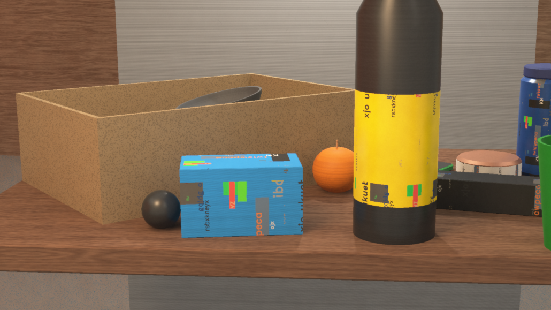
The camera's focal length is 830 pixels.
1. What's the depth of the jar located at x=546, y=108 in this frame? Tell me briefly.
Roughly 110 cm from the viewpoint.
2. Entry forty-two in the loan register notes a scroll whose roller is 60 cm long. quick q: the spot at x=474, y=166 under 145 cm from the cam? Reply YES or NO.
YES
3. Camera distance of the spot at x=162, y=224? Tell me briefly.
Depth: 89 cm.
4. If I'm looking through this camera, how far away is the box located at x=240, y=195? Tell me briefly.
About 87 cm from the camera.
